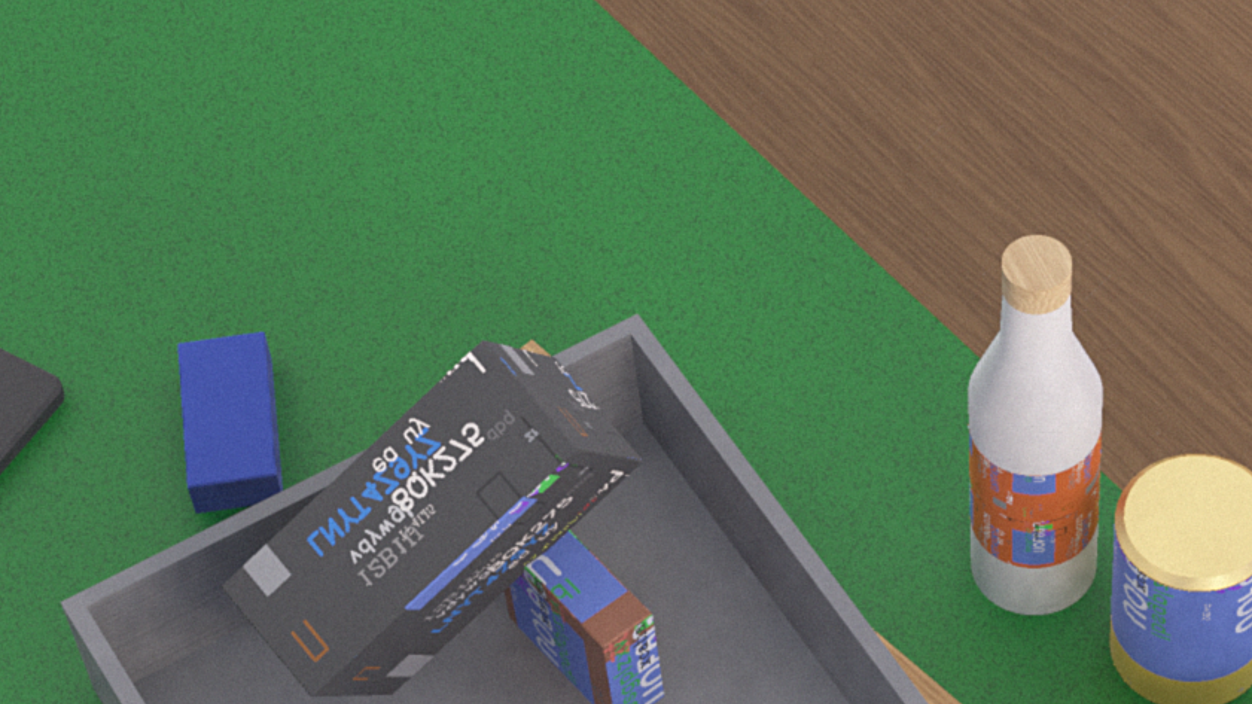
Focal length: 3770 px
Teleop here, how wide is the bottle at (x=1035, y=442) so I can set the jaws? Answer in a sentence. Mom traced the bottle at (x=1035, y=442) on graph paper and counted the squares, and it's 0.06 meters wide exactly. The width of the bottle at (x=1035, y=442) is 0.06 meters.
